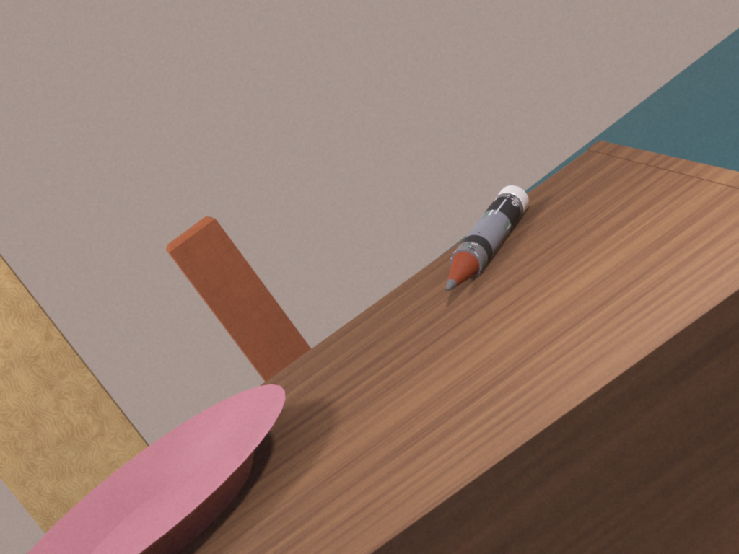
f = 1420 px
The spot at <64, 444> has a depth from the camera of 2362 millimetres.
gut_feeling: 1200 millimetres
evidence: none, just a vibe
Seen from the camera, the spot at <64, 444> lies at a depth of 2362 millimetres.
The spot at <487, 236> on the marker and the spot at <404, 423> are 142 millimetres apart.
